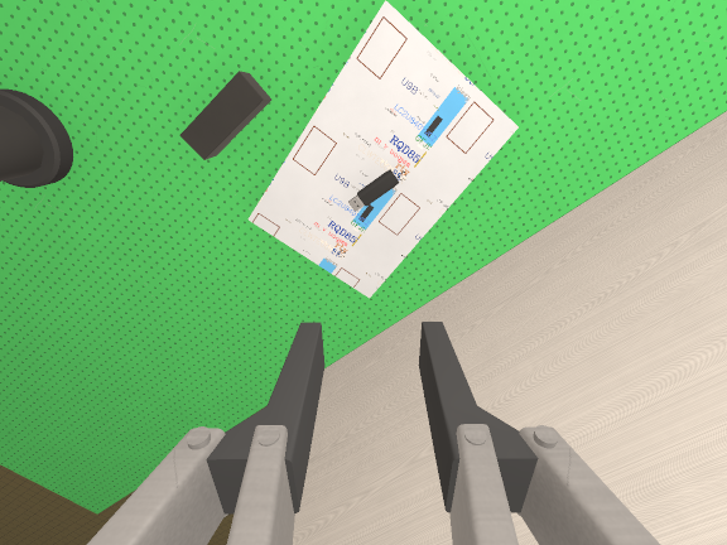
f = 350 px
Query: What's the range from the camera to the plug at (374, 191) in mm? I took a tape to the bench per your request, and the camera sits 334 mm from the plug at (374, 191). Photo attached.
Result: 334 mm
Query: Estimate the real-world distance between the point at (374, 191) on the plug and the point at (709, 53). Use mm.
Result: 338 mm
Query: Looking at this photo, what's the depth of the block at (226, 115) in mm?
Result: 313 mm
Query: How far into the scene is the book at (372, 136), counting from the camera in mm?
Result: 322 mm
